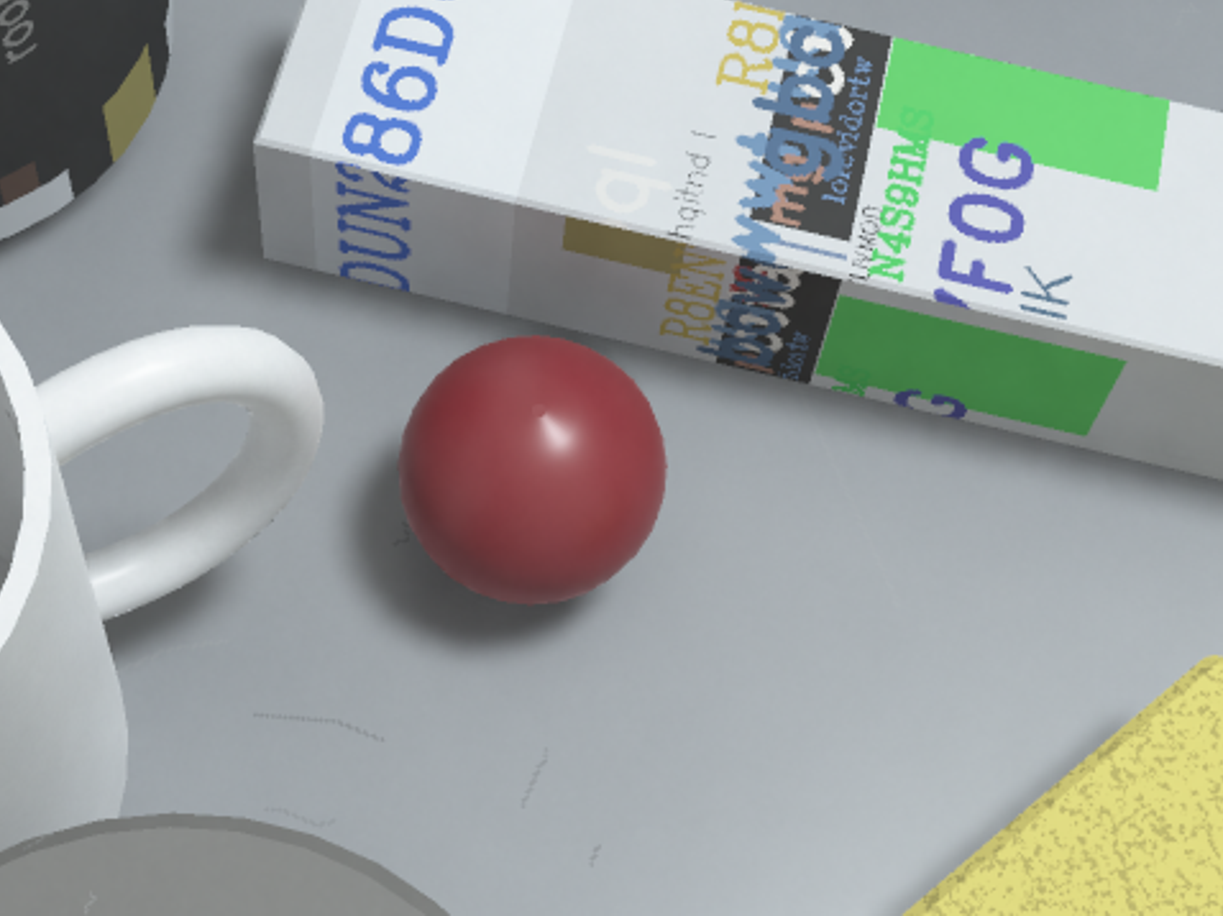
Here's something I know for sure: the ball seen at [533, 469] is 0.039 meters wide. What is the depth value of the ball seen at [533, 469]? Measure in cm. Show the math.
Actual span ≈ 3.9 cm, as given
Opposite edges: (400, 469), (666, 469)
Apparent span = 666 - 400 = 266 px
Focal length ≈ 2560 px
Distance = focal length · actual span / apparent span = 2560 · 3.9 / 266 = 37.5 cm
